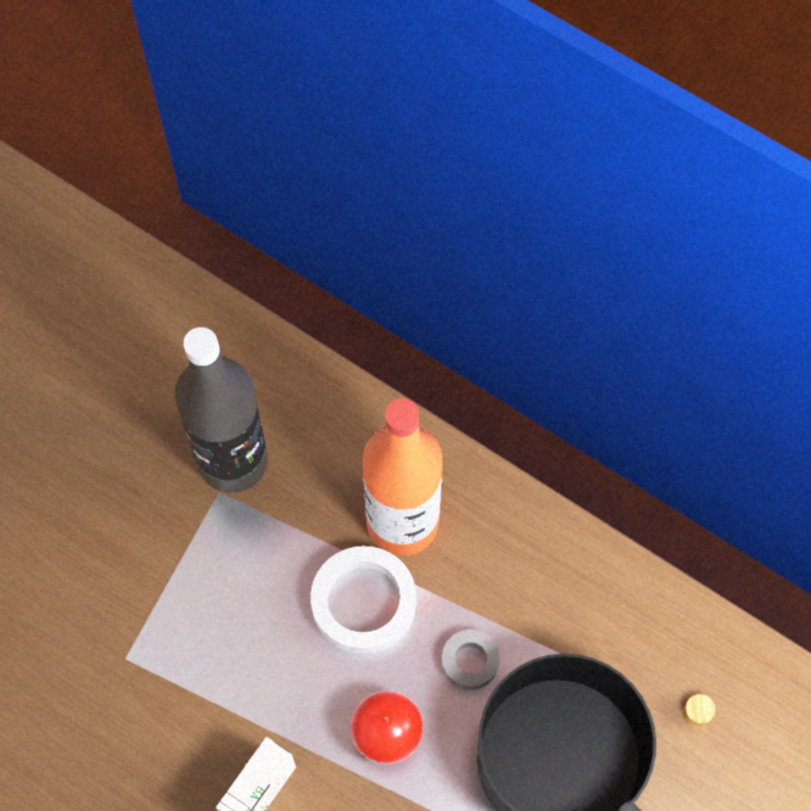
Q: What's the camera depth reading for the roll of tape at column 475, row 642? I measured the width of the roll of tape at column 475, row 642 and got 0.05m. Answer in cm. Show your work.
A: Real span ~ 5.0 cm (your figure)
Edge pixels: (442, 660), (498, 660)
Apparent span = 498 - 442 = 56 px
Focal length ~ 1670 px
Depth = focal length * real span / apparent span = 1670 * 5.0 / 56 = 149.1 cm
